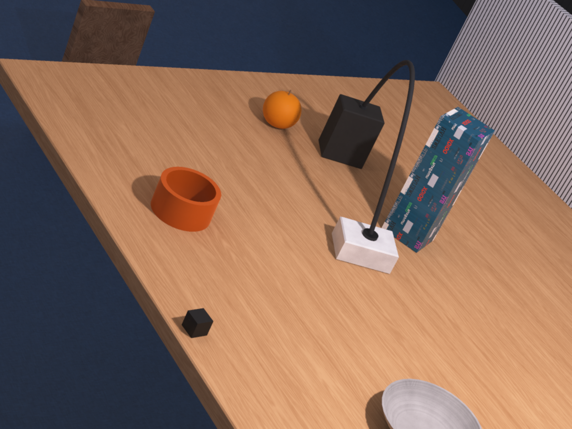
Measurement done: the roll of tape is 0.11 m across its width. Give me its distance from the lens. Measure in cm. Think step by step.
Physical size = 11.0 cm (from the question)
Opposite edges: (156, 187), (215, 210)
Size in pixels = √((215 − 156)² + (210 − 187)²) = 63 px
Focal length ≈ 1150 px
Depth = focal length × physical size / size in pixels = 1150 × 11.0 / 63 = 200.8 cm
